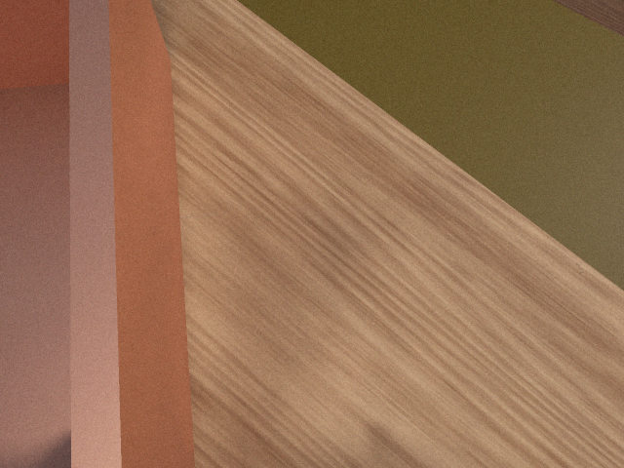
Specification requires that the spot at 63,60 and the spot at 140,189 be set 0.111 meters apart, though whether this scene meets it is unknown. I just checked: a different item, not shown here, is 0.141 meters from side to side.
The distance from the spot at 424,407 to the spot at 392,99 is 0.1 meters.
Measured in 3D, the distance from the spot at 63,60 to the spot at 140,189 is 0.074 meters.
